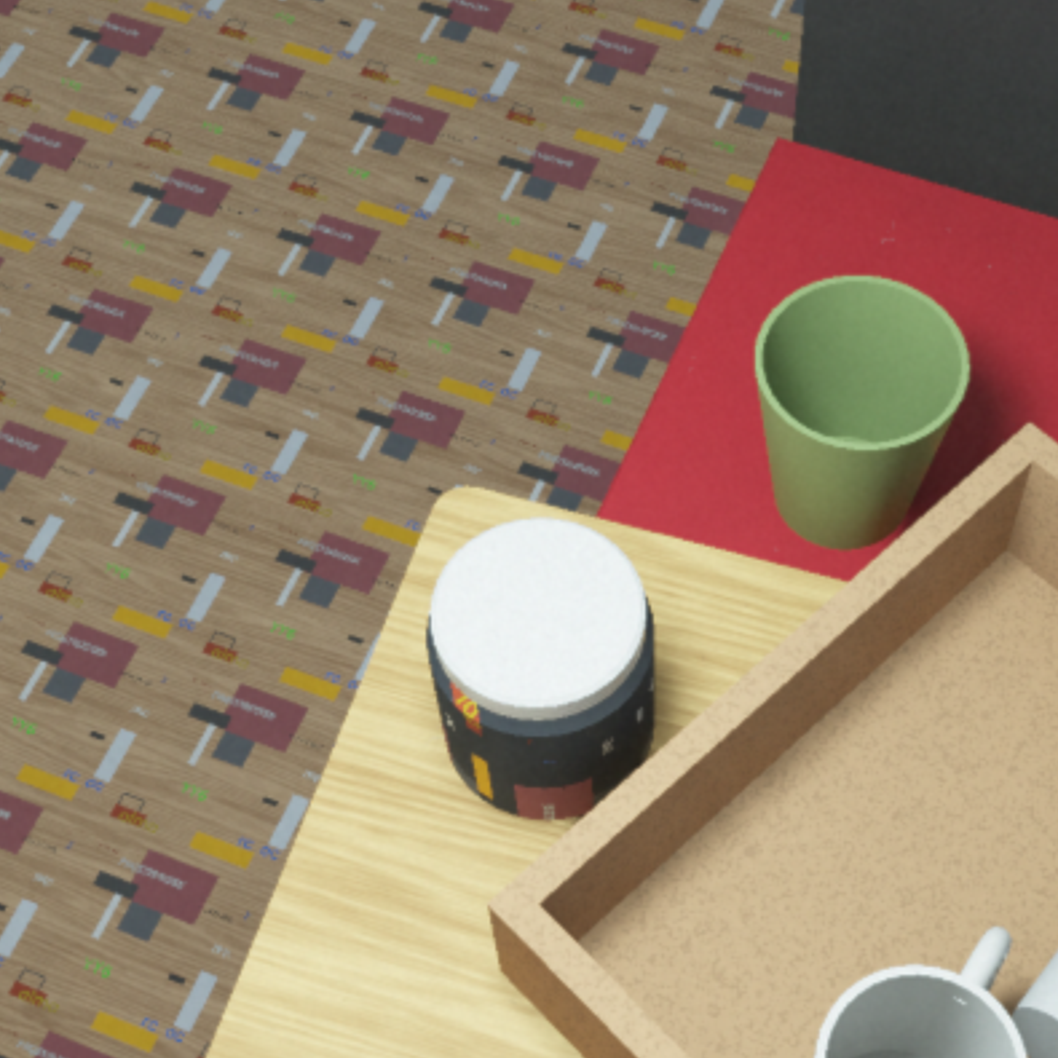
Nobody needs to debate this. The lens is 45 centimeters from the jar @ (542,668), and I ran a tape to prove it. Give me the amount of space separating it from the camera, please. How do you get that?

Depth = 45.0 cm (as stated)
There's nothing to calculate: the depth is 45.0 cm.
